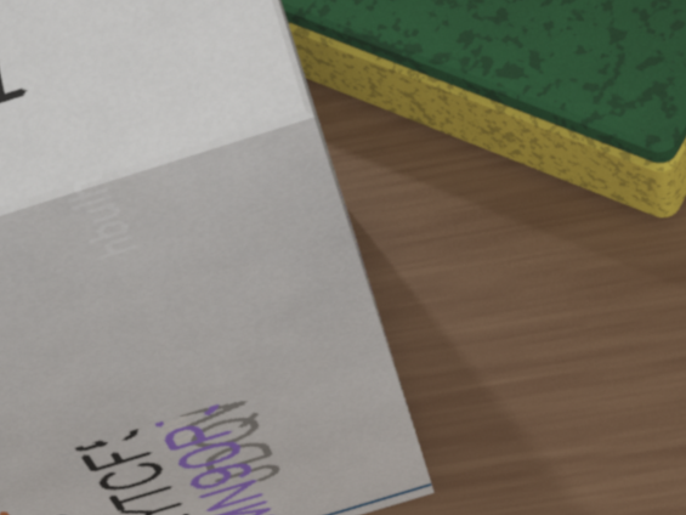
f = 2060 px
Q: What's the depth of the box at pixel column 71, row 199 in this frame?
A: 267 mm from the camera.
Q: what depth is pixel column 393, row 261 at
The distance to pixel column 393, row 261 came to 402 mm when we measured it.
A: 402 mm from the camera.
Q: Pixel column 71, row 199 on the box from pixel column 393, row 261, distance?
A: It comes to 143 mm.
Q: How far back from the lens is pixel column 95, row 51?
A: The camera is 274 mm from pixel column 95, row 51.
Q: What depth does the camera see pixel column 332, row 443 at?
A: The depth is 349 mm.
